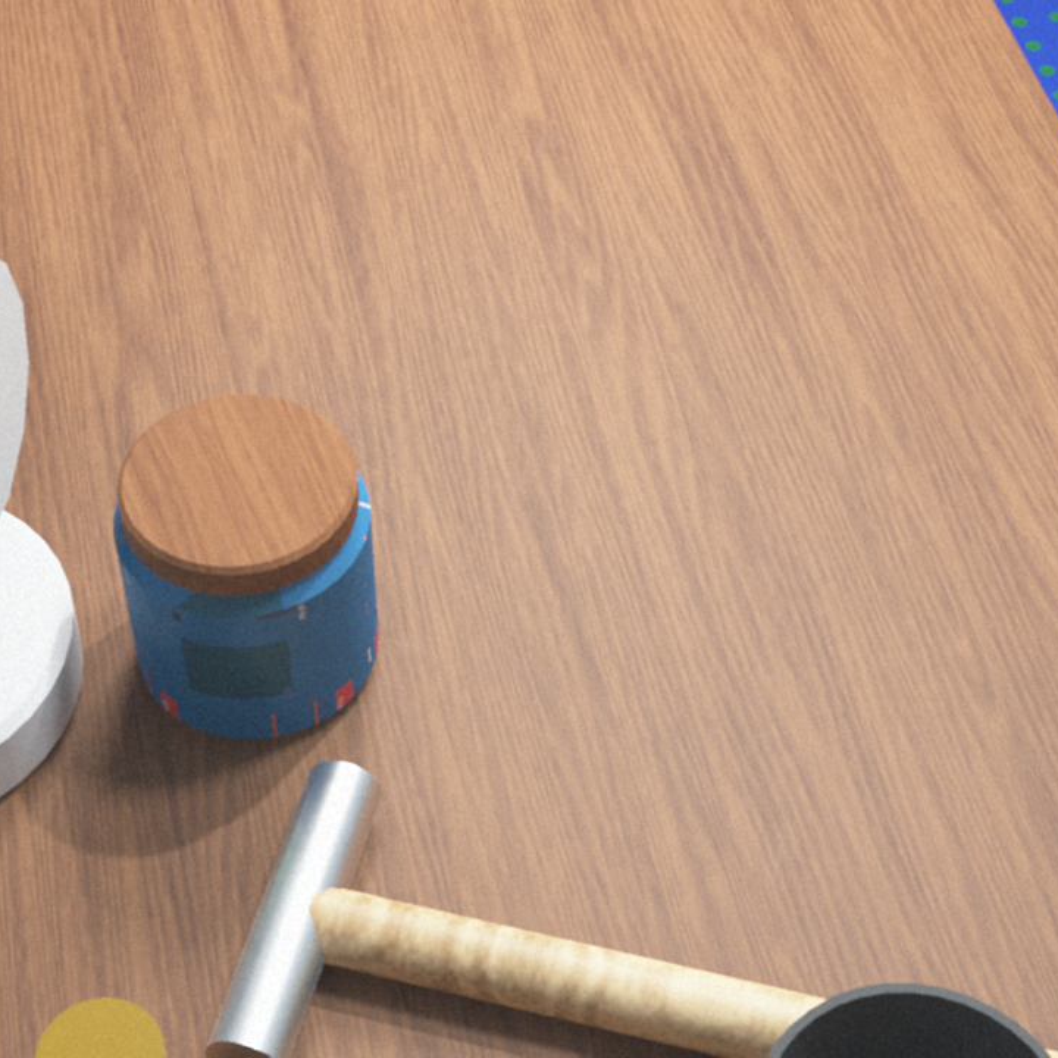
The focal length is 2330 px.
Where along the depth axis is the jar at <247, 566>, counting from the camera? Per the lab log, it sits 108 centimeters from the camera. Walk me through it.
Depth = 108.0 cm (from the question)
No estimate is needed, so the answer is 108.0 cm.
